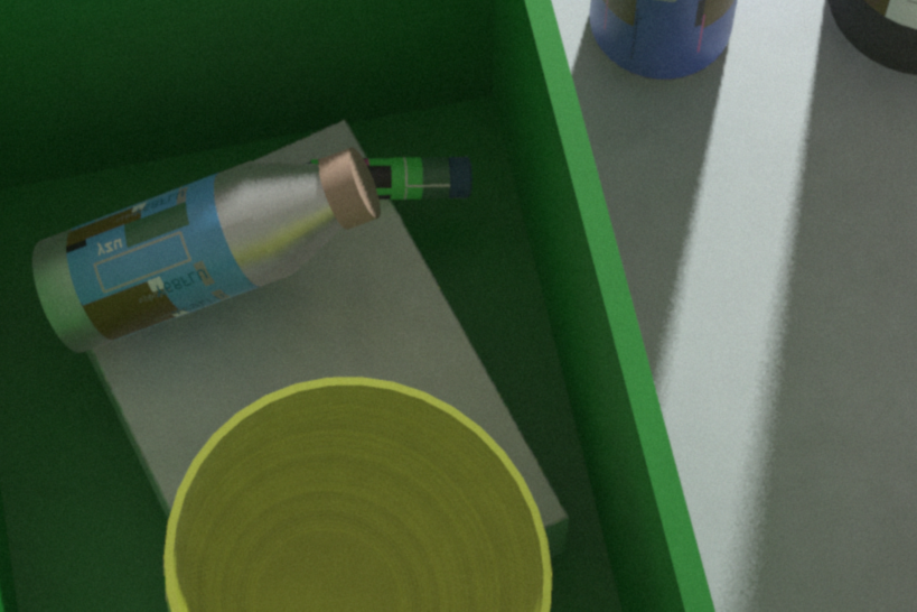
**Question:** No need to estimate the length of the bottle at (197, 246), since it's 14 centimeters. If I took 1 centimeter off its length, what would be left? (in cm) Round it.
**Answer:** It works out to 13 centimeters.

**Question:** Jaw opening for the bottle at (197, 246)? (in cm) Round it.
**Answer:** 5 centimeters

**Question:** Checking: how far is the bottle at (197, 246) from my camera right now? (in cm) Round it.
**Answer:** Depth: 97 centimeters.

